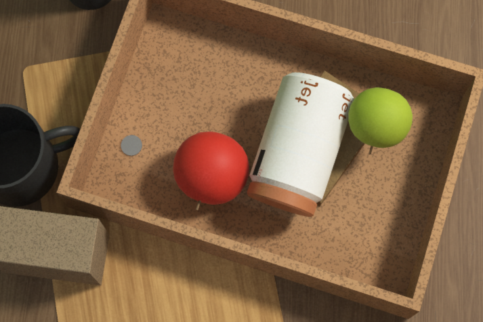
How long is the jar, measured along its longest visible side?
Roughly 5.5 inches.
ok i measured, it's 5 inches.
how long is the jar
5 inches.
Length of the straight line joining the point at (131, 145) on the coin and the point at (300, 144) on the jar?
Roughly 7.3 inches.
